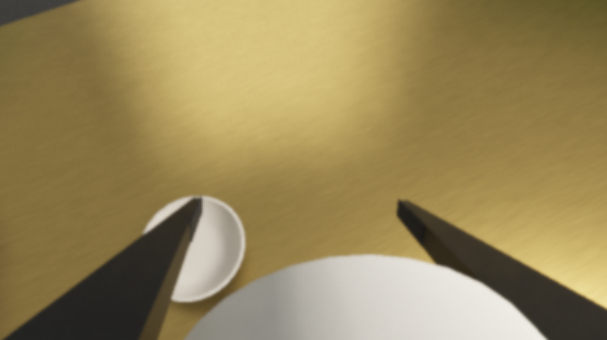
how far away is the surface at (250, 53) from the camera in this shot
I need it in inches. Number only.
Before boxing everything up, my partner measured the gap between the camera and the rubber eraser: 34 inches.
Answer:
24.7
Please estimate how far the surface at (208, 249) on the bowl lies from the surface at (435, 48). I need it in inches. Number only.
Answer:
18.3
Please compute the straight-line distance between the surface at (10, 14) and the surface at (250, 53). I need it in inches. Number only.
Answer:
80.4
